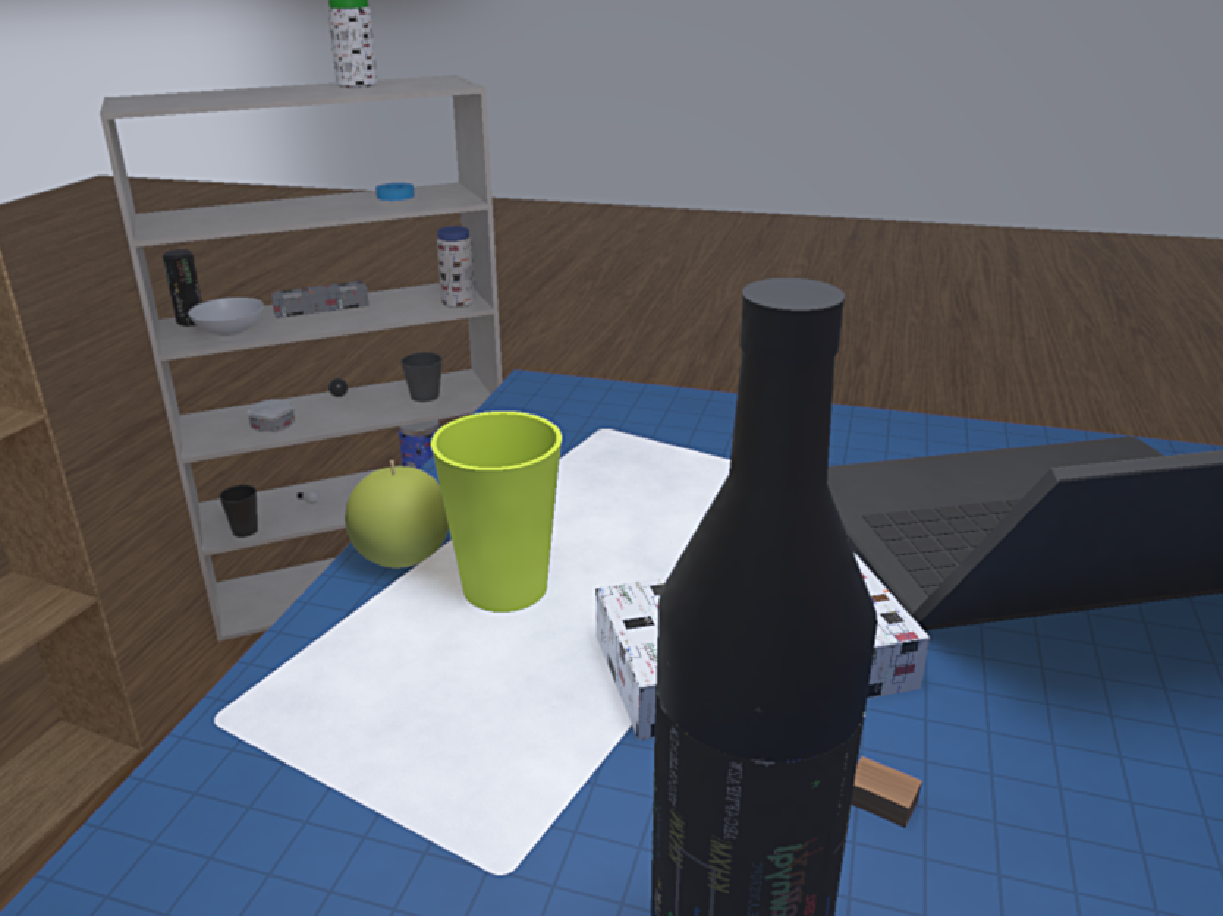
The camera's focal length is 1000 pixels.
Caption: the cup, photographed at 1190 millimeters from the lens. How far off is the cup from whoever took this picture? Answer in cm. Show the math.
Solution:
Distance ≈ 119.0 cm (given)
So the depth is 119.0 cm.
